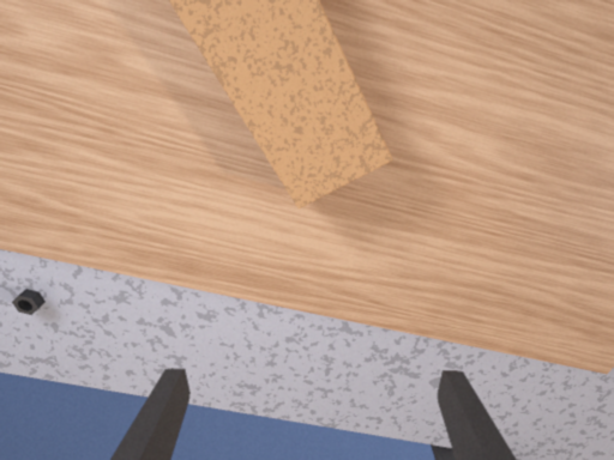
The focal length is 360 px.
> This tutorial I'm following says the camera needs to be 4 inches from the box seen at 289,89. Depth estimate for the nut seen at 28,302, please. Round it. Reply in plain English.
Seen from the camera, the nut seen at 28,302 lies at a depth of 11 inches.
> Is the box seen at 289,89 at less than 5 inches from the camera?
nope
